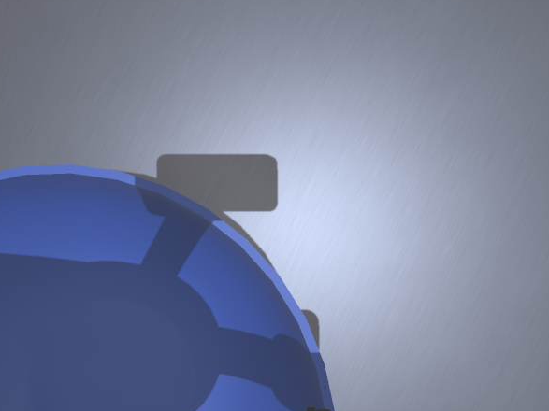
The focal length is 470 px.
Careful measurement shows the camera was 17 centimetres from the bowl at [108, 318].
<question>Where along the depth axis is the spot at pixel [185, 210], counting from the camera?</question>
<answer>13.1 centimetres</answer>
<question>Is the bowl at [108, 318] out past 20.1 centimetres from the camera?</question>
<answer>nope</answer>
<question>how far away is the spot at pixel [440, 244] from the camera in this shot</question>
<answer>17.5 centimetres</answer>
